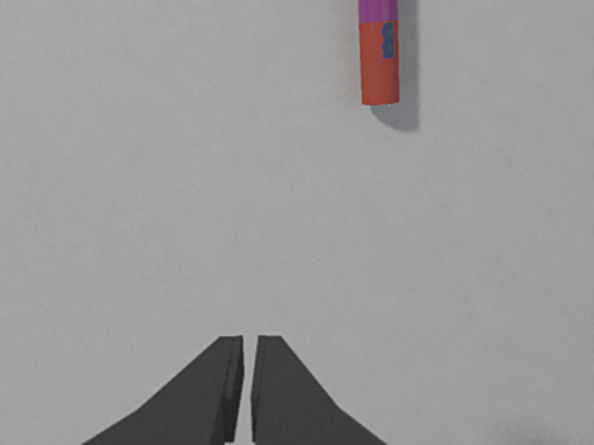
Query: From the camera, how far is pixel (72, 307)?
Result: 24.2 cm
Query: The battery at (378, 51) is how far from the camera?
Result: 19.2 cm
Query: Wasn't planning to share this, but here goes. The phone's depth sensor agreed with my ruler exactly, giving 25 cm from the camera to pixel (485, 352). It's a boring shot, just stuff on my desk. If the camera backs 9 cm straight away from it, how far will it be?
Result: 34 cm
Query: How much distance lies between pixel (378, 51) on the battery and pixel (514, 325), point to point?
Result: 13.8 cm
